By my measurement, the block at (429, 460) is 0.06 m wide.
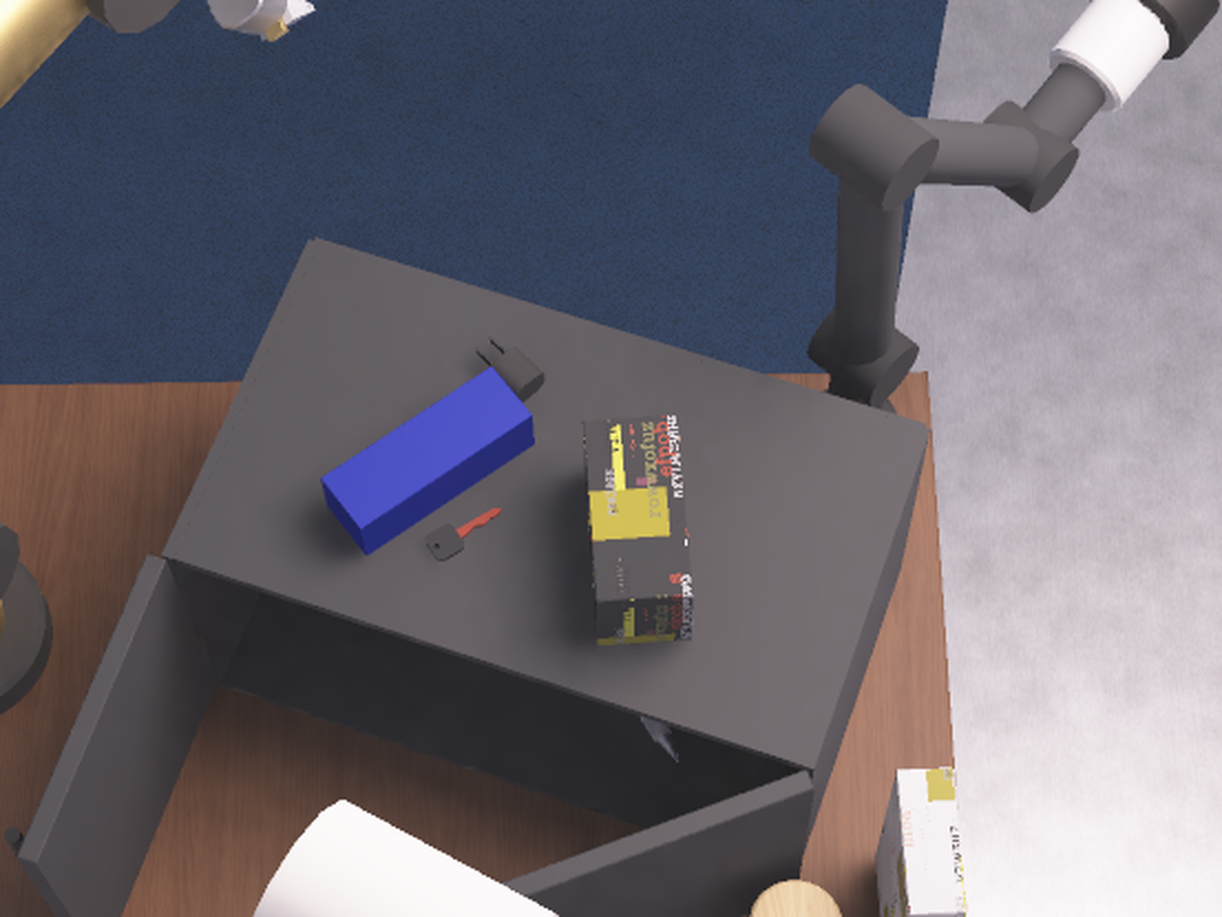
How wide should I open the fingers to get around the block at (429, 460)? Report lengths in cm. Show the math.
True size = 6.0 cm (from the question)
Answer: 6.0 cm
